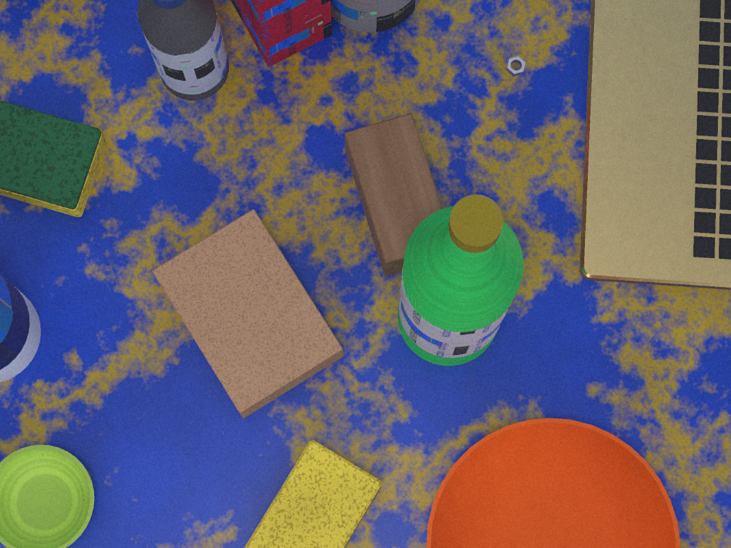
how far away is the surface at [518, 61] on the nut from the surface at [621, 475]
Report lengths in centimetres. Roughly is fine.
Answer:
33 cm
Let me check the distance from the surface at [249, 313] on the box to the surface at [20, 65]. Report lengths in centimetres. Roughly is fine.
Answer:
27 cm
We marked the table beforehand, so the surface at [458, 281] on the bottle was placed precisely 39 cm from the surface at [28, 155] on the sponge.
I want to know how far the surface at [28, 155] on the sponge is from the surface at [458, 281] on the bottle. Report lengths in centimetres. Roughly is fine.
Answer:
39 cm
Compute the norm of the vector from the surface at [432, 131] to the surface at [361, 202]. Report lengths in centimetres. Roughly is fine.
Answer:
8 cm
